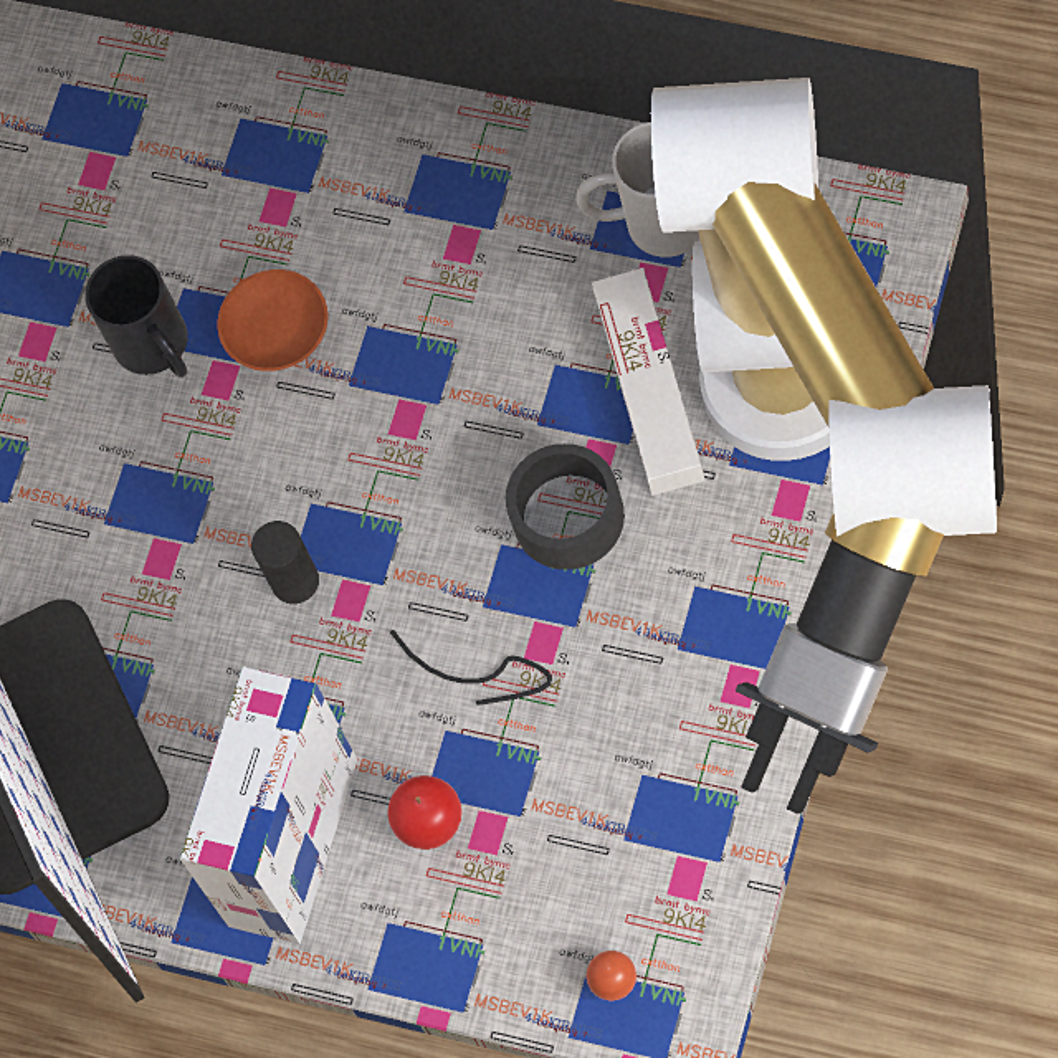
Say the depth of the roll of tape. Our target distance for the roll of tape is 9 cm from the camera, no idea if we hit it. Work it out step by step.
Actual span ~ 9.1 cm
Endpoints: (512, 521), (618, 491)
Apparent span = sqrt((618 - 512)**2 + (521 - 491)**2) = 110 px
Focal length ~ 4040 px
Depth = focal length * actual span / apparent span = 4040 * 9.1 / 110 = 334.2 cm
